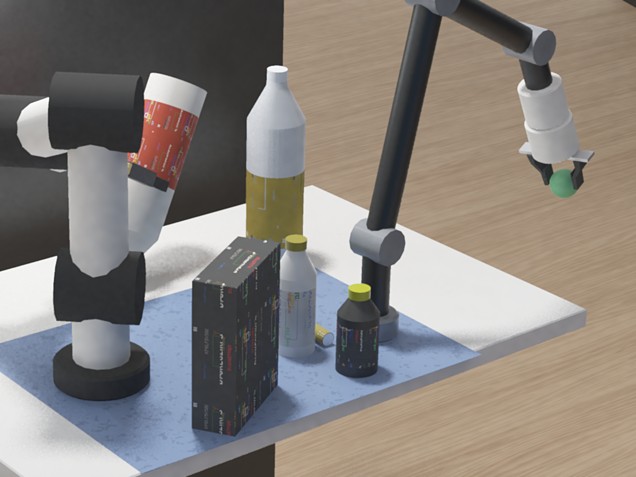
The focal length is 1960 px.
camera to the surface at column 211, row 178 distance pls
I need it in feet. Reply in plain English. Approximately 10.9ft.
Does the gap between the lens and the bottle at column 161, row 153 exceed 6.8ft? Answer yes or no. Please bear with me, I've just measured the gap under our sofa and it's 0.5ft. yes
